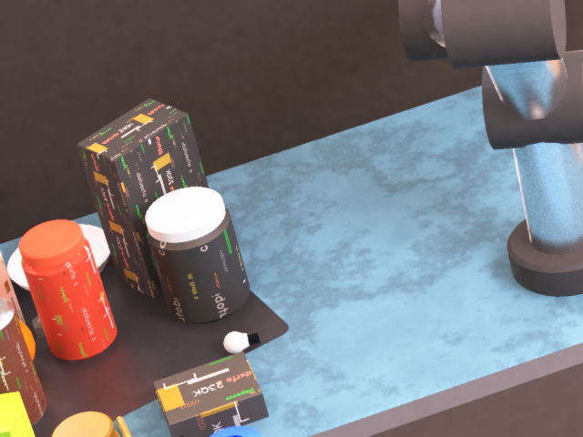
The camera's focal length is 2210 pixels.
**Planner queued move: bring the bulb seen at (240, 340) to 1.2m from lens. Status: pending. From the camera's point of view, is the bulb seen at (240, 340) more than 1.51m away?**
Yes.

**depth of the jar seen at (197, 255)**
2.14m.

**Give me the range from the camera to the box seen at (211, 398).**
2.04m.

